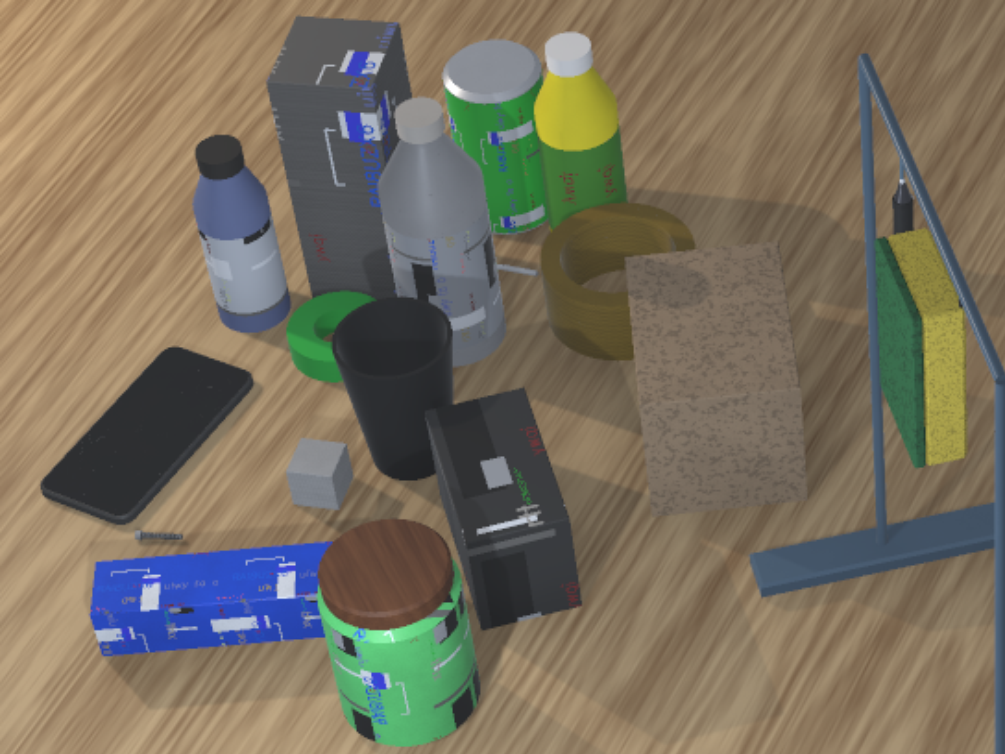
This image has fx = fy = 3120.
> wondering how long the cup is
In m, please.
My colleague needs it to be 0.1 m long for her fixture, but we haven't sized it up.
Roughly 0.11 m
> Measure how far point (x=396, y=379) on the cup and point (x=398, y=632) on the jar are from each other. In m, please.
Roughly 0.21 m
